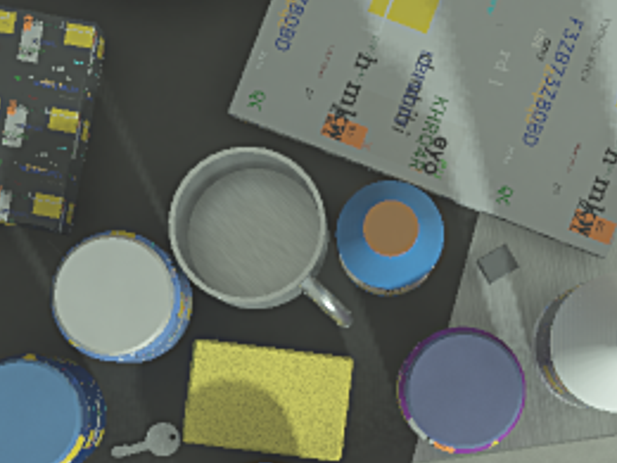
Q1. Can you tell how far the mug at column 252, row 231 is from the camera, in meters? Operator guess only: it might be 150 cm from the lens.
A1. 1.44

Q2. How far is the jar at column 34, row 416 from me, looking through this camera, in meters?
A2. 1.33

